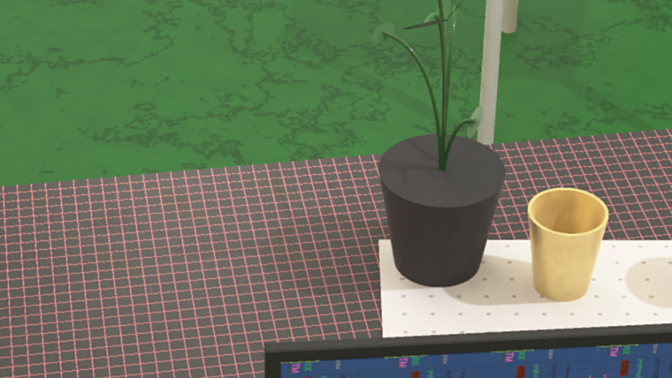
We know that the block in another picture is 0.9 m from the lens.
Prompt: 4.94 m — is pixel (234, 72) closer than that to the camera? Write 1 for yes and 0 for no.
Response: 1

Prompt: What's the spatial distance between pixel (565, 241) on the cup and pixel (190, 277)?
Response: Approximately 0.37 m.

